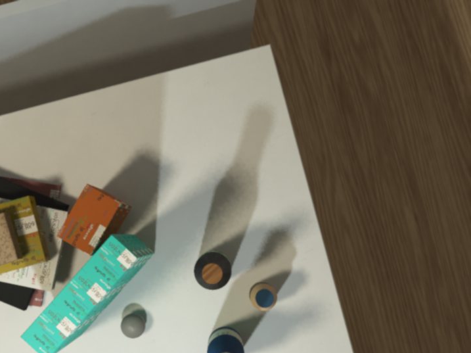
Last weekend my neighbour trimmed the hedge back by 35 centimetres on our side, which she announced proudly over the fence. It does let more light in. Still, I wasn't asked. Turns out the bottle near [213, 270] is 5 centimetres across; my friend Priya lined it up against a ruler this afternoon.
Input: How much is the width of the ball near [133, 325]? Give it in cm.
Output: 4 centimetres.
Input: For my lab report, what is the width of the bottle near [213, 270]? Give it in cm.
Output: 5 centimetres.
